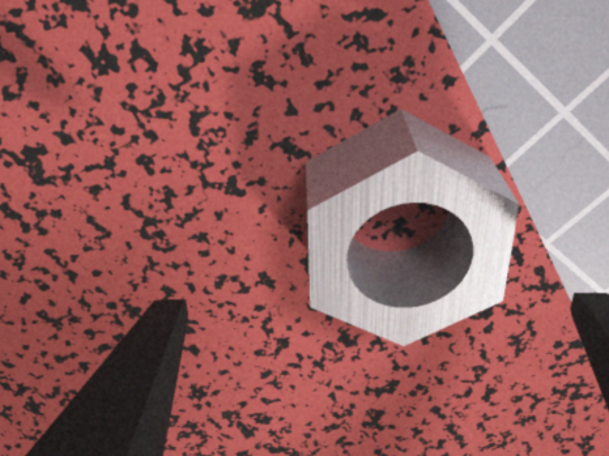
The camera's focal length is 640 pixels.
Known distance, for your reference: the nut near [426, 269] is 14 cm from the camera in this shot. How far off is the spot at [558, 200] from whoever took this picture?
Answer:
14.4 cm.
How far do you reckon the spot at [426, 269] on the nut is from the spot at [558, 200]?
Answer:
3.5 cm.
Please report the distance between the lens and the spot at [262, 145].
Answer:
13.5 cm.
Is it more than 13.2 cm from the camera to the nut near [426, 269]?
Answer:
Yes.
